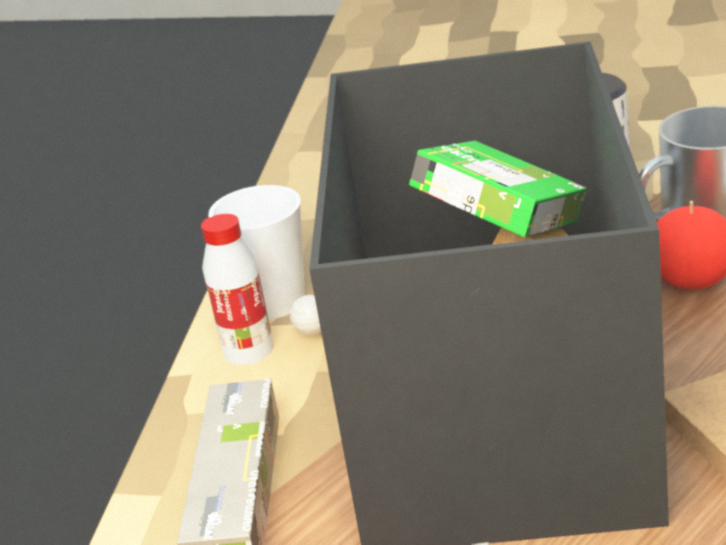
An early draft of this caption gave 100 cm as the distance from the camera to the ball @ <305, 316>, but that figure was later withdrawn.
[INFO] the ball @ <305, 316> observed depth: 109 cm
